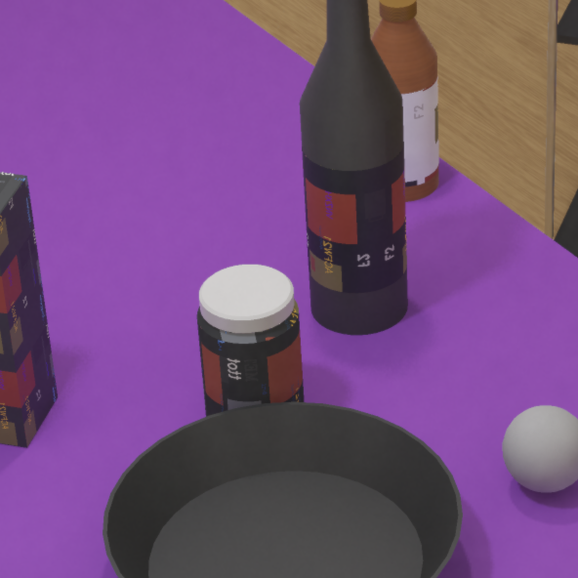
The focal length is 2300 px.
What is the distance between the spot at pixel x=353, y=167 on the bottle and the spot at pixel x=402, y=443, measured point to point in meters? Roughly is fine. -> Roughly 0.2 meters.
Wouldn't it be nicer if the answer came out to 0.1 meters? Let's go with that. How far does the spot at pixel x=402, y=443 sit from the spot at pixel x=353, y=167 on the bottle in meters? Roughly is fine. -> Roughly 0.2 meters.
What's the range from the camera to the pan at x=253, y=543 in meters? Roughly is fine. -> Roughly 1.6 meters.
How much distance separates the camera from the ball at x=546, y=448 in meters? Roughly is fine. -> Roughly 1.6 meters.
